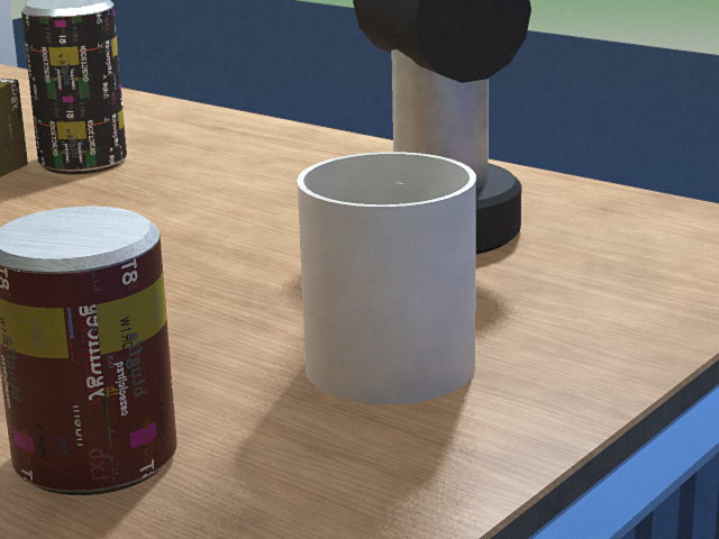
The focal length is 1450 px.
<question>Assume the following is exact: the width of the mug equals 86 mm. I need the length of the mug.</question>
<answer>135 mm</answer>
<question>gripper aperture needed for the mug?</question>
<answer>86 mm</answer>
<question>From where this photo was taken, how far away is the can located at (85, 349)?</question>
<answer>610 mm</answer>
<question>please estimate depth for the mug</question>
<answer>689 mm</answer>
